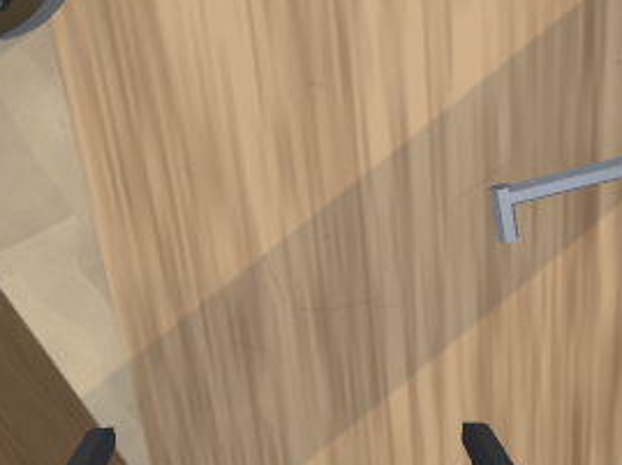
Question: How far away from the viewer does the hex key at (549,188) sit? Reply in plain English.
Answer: Approximately 20.3 cm.

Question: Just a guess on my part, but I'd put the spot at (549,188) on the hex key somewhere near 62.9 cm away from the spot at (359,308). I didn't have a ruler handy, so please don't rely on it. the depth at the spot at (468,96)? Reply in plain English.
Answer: Its depth is about 19.9 cm.

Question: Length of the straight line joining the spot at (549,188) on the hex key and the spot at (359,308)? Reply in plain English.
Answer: Just about 7.5 cm.

